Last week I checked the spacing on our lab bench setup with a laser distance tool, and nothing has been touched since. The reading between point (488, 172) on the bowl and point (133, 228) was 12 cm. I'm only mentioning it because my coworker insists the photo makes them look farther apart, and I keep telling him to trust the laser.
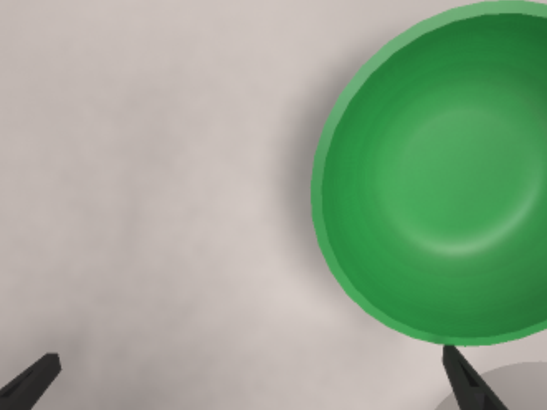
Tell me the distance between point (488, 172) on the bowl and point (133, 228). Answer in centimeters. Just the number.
12
